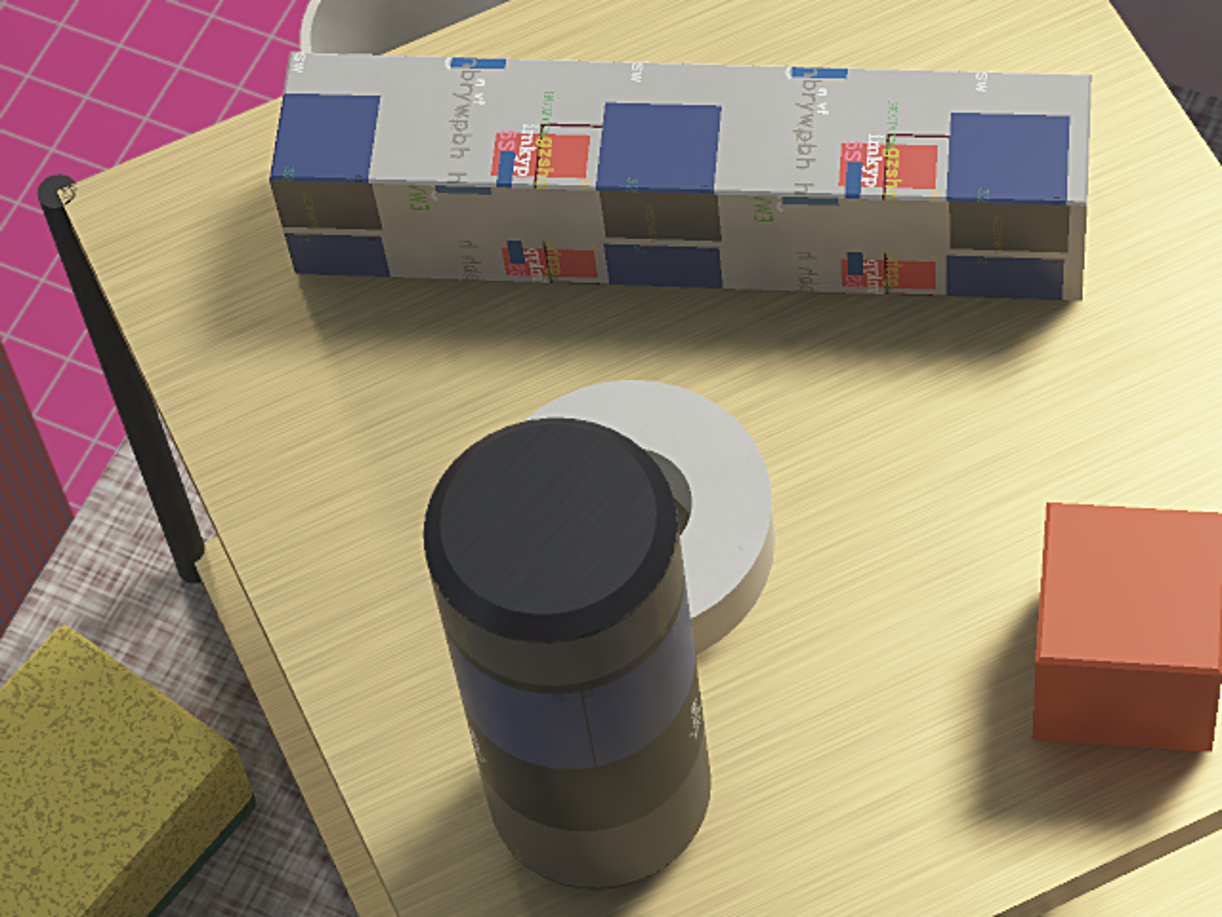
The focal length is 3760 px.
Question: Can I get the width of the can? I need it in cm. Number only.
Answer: 5.2

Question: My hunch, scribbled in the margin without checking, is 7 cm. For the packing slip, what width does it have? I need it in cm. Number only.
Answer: 5.2

